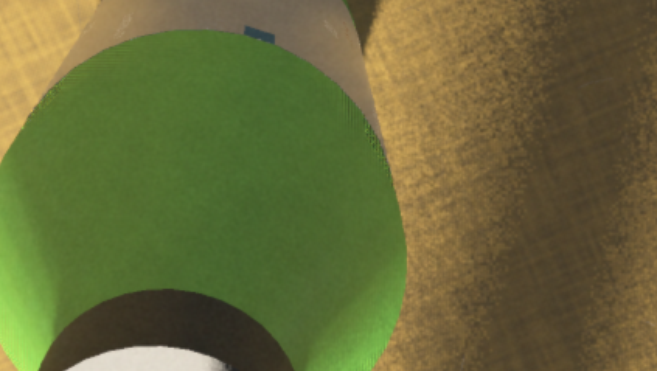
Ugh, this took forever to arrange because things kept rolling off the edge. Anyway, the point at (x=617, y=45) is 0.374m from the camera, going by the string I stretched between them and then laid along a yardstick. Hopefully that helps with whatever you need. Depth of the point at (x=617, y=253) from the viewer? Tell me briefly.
Relative to the camera, the point at (x=617, y=253) sits at a depth of 0.398m.
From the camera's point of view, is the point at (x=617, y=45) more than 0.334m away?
Yes.
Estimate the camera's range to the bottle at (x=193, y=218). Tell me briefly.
Seen from the camera, the bottle at (x=193, y=218) lies at a depth of 0.19m.
